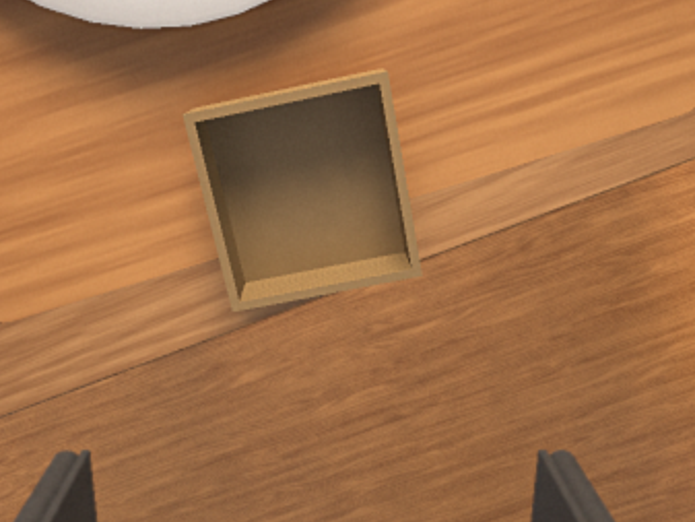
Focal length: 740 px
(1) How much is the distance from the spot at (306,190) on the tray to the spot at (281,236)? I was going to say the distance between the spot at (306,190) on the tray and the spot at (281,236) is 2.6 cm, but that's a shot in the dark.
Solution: Approximately 2.8 cm
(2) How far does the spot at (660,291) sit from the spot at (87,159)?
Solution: Approximately 124.2 cm
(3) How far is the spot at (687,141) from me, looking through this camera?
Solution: Approximately 38.7 cm
